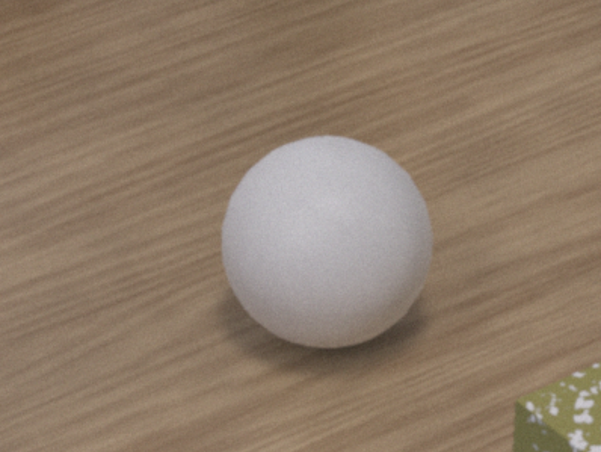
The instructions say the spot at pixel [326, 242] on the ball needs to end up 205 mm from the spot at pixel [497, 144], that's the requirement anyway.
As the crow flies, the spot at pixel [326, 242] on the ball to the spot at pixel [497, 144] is 137 mm.
